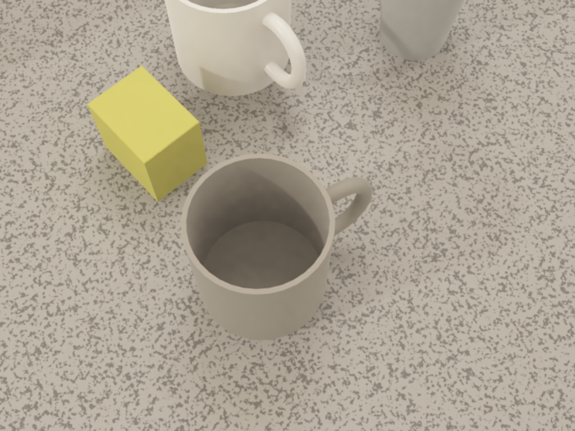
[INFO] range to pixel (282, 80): 0.527m
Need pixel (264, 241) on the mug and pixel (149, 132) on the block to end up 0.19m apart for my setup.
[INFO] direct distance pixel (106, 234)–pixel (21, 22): 0.201m
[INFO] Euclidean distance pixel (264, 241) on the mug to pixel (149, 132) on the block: 0.105m
